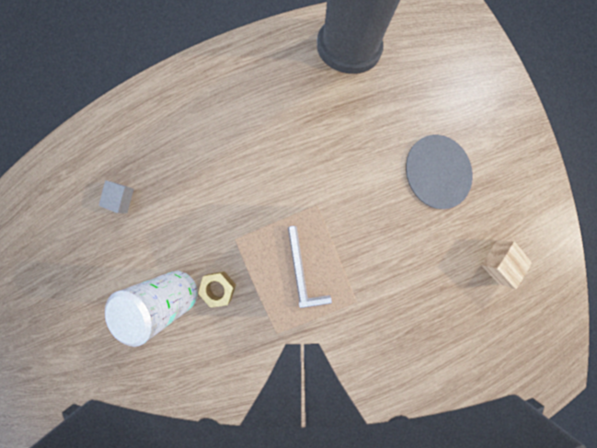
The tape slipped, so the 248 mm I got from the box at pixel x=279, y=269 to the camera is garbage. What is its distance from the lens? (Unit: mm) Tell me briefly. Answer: Roughly 294 mm from the viewpoint.
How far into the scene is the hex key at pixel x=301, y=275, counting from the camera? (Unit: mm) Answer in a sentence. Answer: Its depth is about 286 mm.
